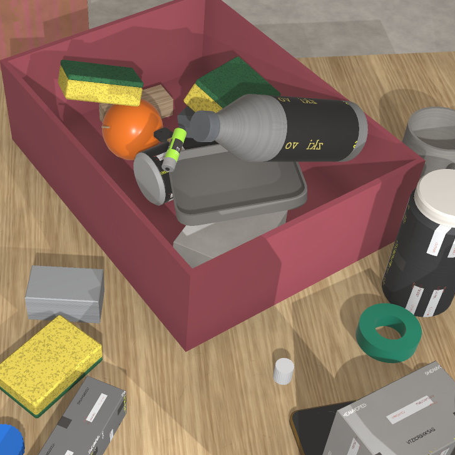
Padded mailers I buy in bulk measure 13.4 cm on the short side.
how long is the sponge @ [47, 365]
9.7 cm
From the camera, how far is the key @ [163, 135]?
97.3 cm
